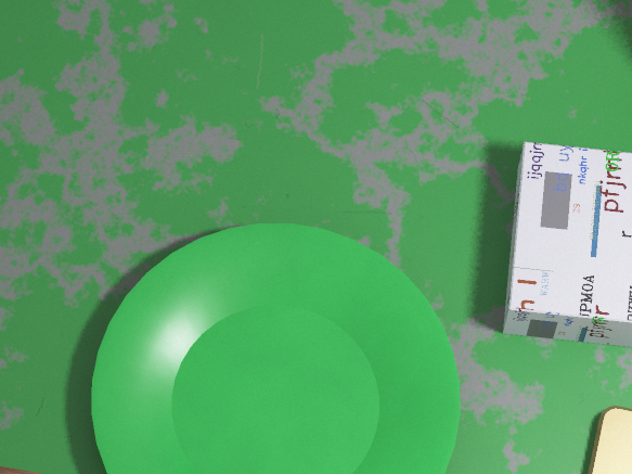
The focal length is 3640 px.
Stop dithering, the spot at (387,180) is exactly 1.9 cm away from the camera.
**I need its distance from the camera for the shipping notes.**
About 1.86m, going by the photo. Is 1.9 cm a typo?

